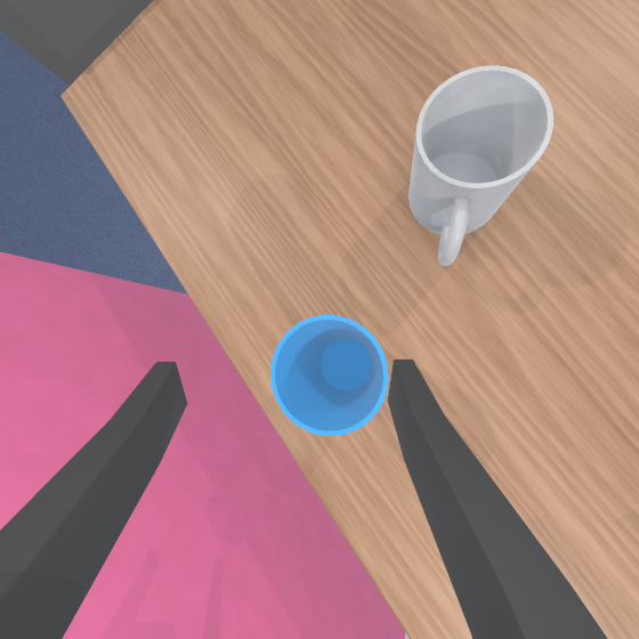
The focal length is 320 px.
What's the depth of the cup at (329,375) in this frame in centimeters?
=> about 29 centimetres
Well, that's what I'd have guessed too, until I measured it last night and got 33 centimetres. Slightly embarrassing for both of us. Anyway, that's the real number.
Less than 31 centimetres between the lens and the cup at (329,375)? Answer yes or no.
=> no
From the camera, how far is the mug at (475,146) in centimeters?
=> about 30 centimetres
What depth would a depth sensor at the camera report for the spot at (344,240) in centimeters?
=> about 34 centimetres
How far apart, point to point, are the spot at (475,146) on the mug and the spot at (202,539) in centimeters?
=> about 69 centimetres
